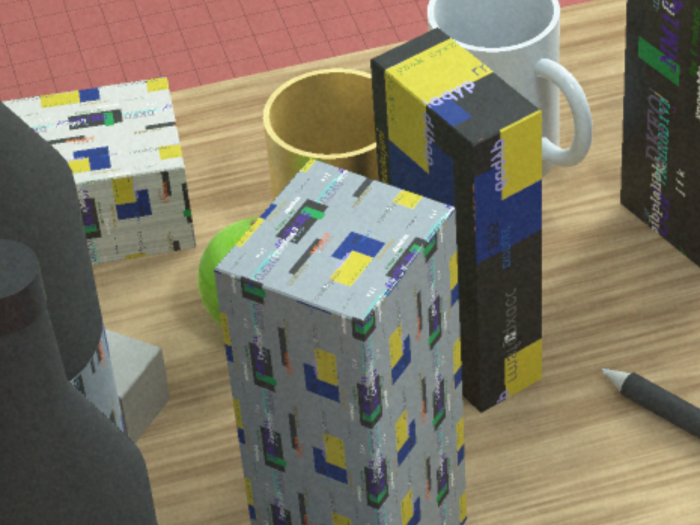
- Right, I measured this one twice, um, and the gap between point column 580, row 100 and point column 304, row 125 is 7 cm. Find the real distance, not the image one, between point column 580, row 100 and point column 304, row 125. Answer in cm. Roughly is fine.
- 7 cm
